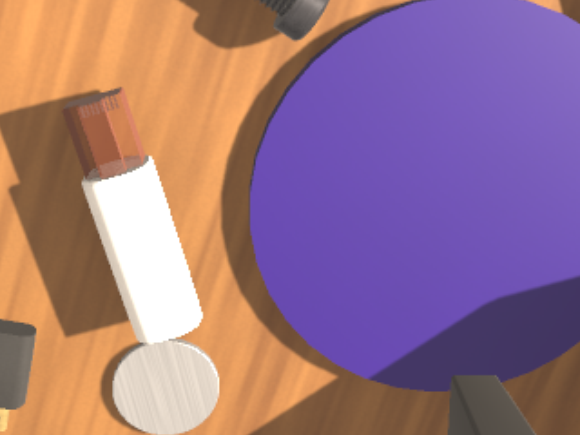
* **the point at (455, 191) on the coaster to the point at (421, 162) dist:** 1 centimeter
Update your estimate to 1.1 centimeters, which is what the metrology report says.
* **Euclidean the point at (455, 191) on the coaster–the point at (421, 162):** 1.1 centimeters
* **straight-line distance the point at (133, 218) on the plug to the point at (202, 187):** 2.1 centimeters
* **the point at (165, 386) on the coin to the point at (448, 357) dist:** 6.9 centimeters
